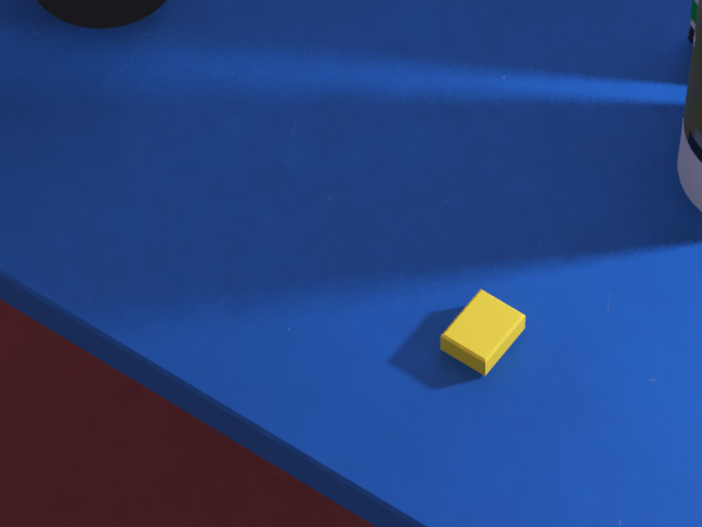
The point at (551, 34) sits 1.6 metres from the camera.
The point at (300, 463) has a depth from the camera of 1.5 metres.
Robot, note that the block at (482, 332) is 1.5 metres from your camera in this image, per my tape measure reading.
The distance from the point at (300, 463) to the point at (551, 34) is 0.3 metres.
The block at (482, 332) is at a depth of 1.5 metres.
